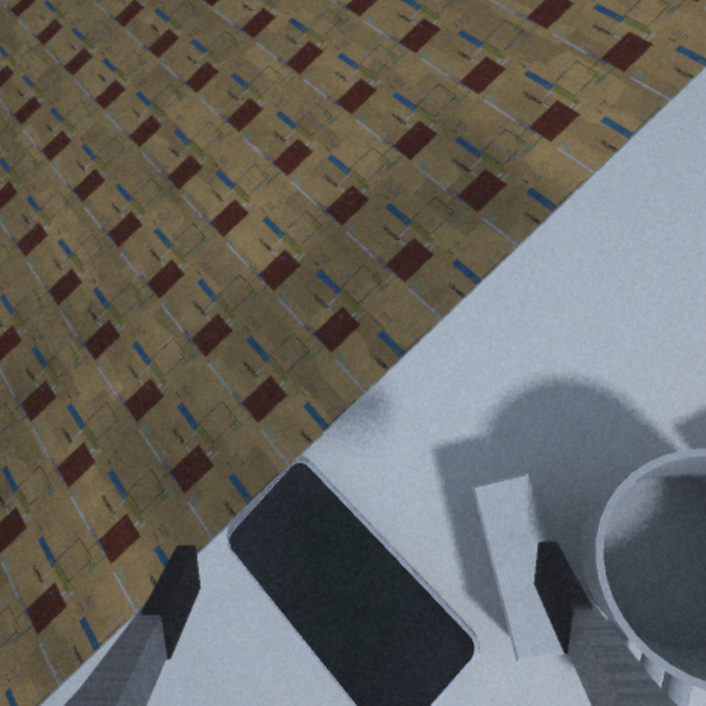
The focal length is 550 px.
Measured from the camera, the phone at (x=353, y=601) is 30.8 centimeters away.
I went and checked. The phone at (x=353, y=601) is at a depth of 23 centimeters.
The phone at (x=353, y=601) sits 23 centimeters from the camera.
